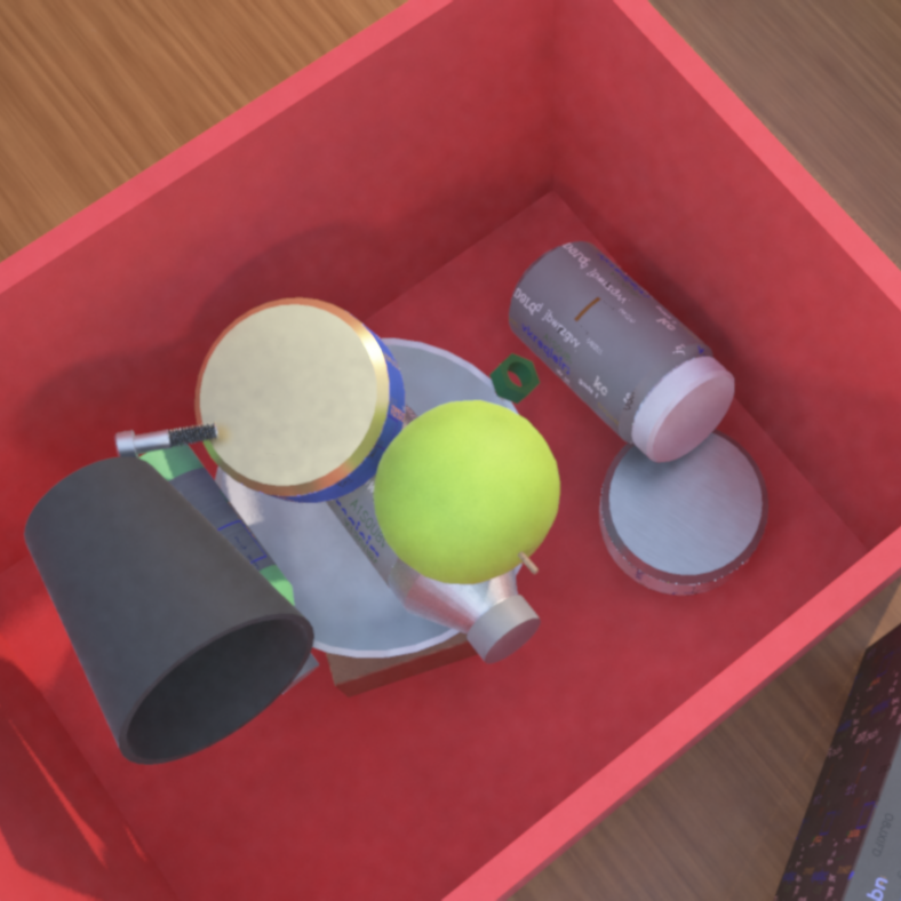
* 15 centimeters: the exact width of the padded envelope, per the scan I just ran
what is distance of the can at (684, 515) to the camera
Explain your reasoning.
Physical size ~ 8.5 cm
Opposite edges: (600, 528), (768, 501)
Size in the image = sqrt((768 - 600)**2 + (528 - 501)**2) = 170 px
Focal length ~ 1350 px
Distance = focal length * physical size / size in the image = 1350 * 8.5 / 170 = 67.5 cm
